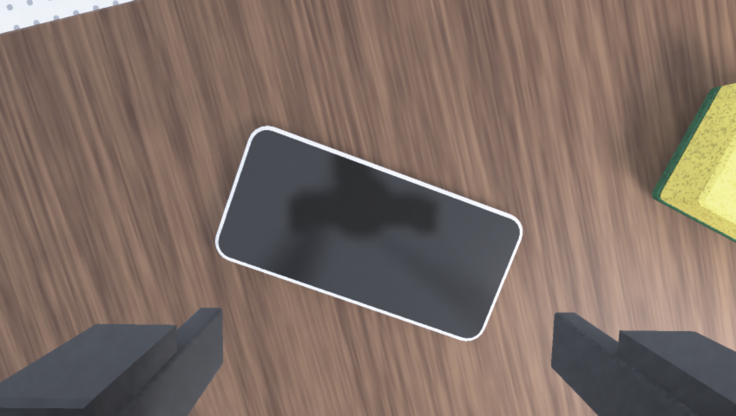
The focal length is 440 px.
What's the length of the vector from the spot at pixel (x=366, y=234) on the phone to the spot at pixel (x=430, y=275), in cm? 4.1
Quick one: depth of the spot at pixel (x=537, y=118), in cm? 23.6
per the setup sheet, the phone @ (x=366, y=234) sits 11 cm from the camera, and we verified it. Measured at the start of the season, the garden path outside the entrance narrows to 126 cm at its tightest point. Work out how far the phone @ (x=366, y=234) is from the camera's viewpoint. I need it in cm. 11
